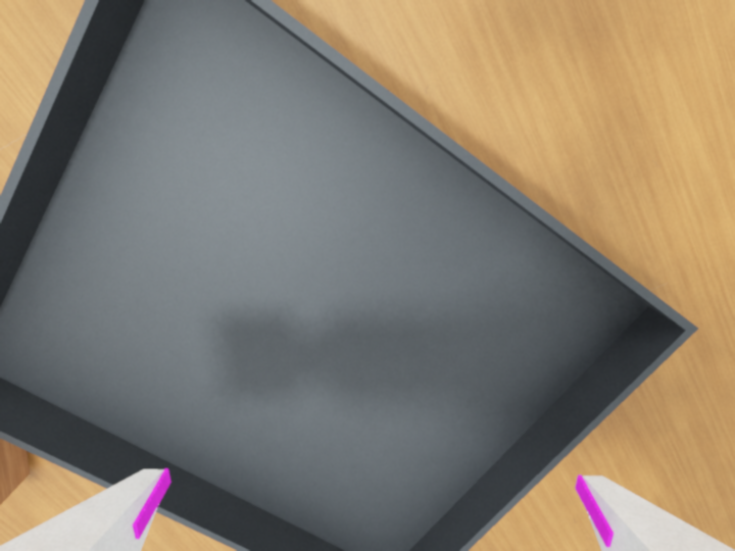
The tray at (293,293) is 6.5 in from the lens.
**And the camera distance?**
That's 6.5 in.

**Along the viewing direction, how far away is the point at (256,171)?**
The camera is 5.9 in from the point at (256,171).

